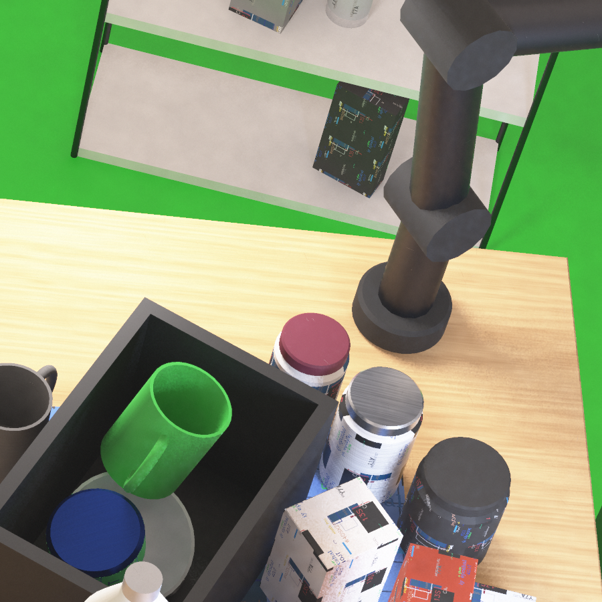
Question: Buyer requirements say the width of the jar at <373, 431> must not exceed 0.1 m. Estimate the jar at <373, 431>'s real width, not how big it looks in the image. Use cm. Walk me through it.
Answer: Distance ≈ 277.1 cm
Edges: (333, 420), (412, 446)
Size in pixels = √((412 - 333)² + (446 - 420)²) = 83 px
Focal length ≈ 3030 px
True size = distance · size in pixels / focal length = 277.1 · 83 / 3030 = 7.6 cm
